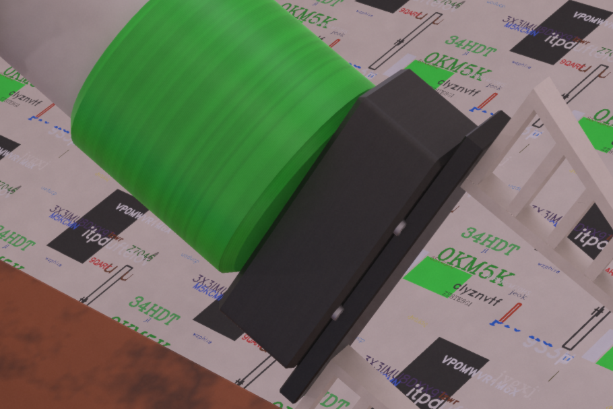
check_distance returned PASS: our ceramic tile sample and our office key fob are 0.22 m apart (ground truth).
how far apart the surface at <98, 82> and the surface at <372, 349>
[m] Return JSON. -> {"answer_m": 1.428}
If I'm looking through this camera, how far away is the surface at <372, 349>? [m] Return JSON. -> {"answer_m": 1.966}
